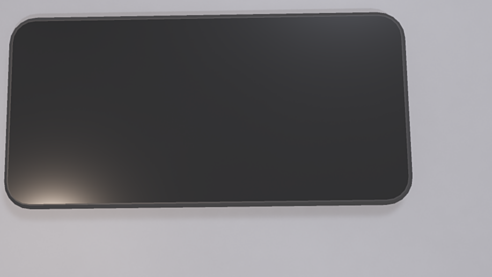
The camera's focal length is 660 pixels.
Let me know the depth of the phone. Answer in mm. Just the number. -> 255
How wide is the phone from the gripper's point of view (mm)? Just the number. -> 74
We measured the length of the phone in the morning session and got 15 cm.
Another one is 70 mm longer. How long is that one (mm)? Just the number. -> 220
